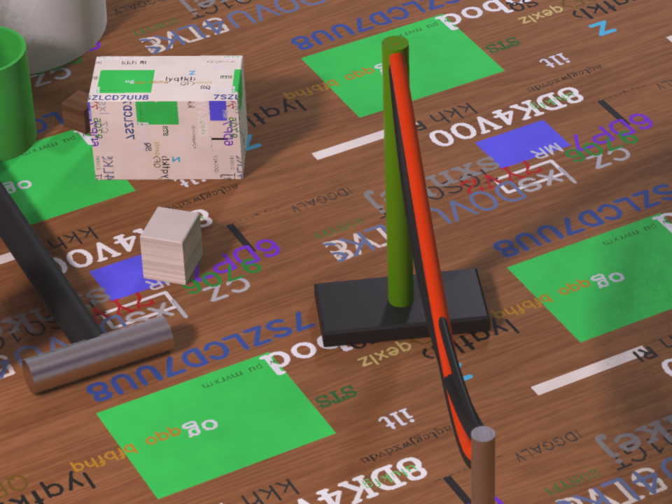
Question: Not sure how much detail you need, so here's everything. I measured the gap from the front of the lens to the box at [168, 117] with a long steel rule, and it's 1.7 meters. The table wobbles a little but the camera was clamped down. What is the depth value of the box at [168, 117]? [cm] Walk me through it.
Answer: Distance ≈ 170.0 cm (given)
So the depth is 170.0 cm.
